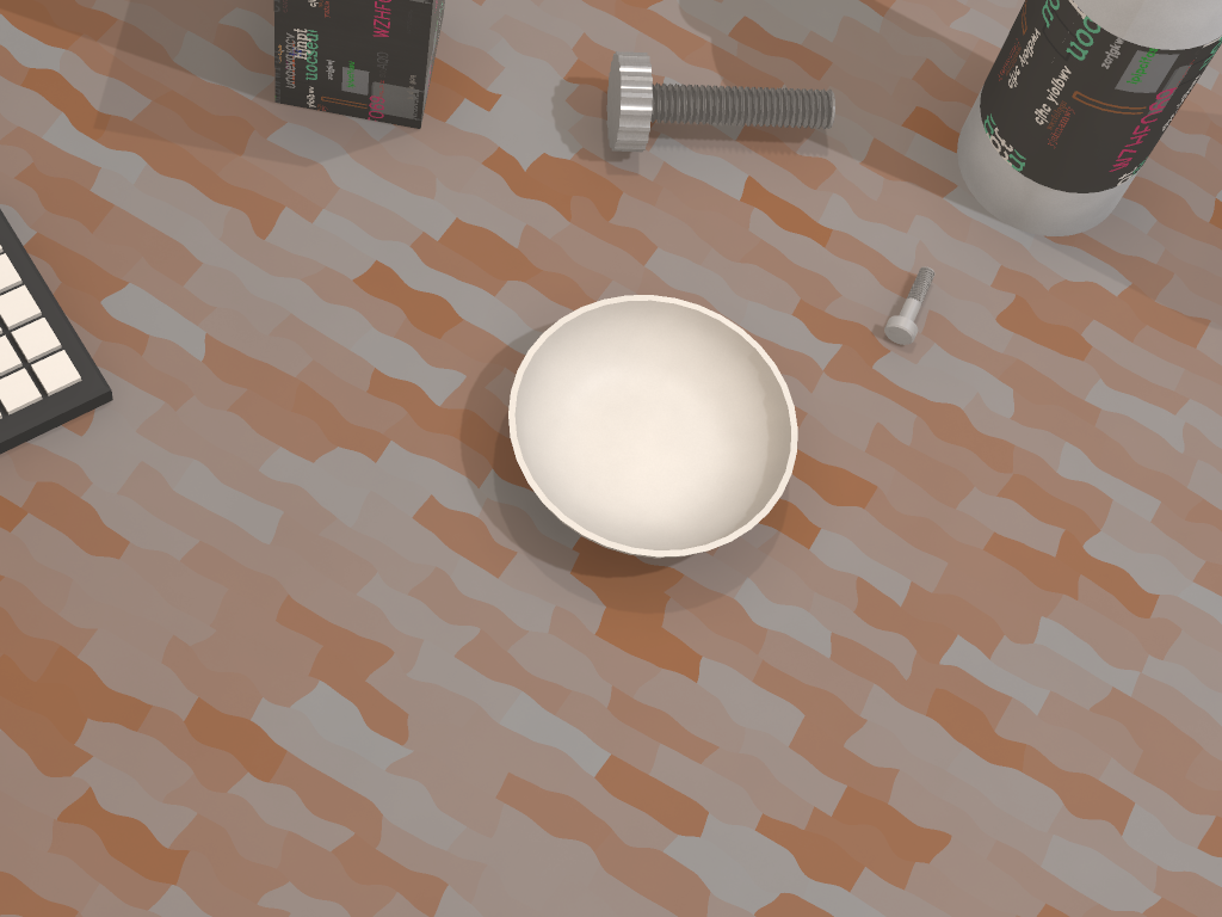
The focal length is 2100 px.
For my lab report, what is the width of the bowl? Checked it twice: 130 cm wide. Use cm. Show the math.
130 cm can't be right, so I'll go by the picture.
Distance from the camera ≈ 94.6 cm
Endpoints: (510, 426), (796, 426)
Apparent span = 796 - 510 = 286 px
True span = distance from the camera · apparent span / focal length = 94.6 · 286 / 2100 = 12.9 cm
